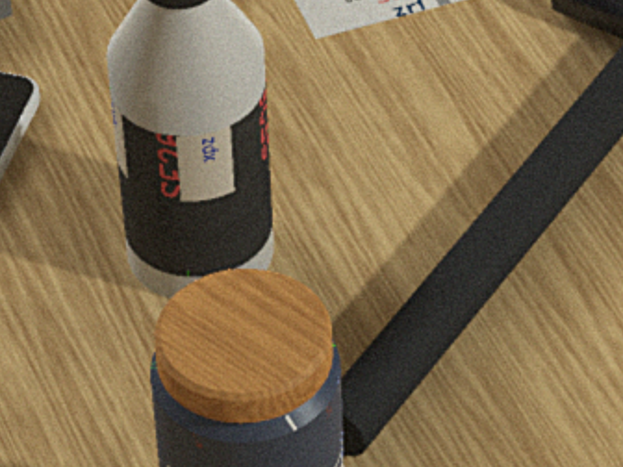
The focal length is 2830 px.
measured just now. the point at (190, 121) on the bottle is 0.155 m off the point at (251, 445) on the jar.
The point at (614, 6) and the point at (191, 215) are 0.204 m apart.
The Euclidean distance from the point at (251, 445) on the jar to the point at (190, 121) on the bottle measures 0.155 m.
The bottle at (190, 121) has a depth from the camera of 0.927 m.
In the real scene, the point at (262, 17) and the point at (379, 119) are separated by 0.073 m, point to point.
